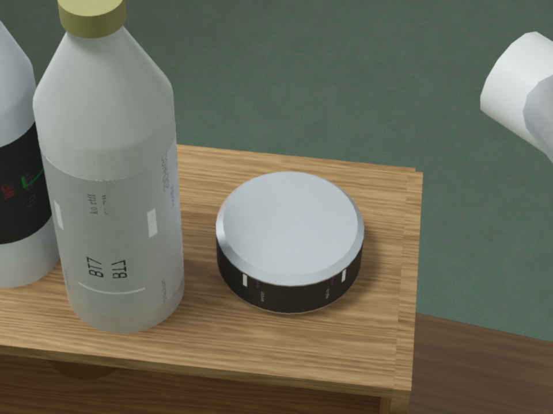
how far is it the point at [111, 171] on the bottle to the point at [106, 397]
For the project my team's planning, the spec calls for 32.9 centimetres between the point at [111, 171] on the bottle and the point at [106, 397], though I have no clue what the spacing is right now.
Somewhere around 28.6 centimetres.
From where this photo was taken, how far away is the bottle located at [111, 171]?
58.8 centimetres.
